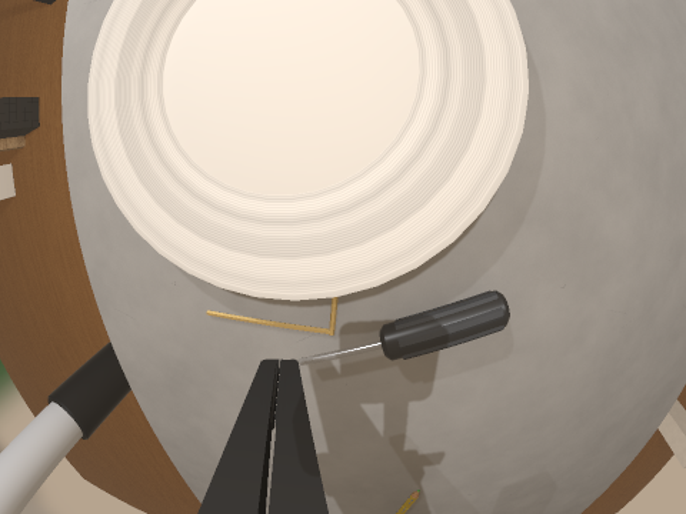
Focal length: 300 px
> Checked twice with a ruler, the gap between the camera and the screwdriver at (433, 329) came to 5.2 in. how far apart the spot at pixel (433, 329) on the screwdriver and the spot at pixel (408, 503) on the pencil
8.1 in
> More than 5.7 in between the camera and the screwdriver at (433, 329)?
No
